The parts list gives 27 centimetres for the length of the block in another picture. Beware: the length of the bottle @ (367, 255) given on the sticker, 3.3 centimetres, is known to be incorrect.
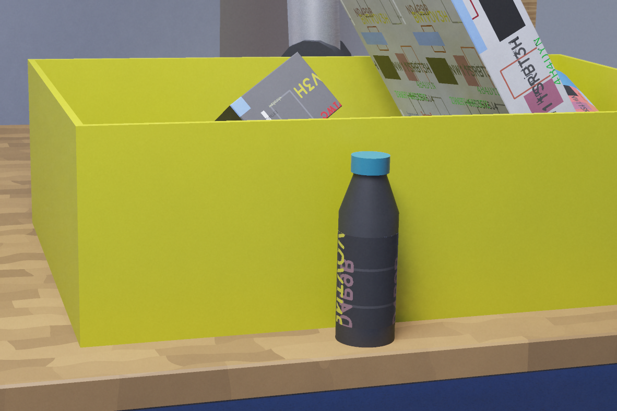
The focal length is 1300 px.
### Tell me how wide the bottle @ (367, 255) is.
4.6 centimetres.

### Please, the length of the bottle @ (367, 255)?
15.1 centimetres.

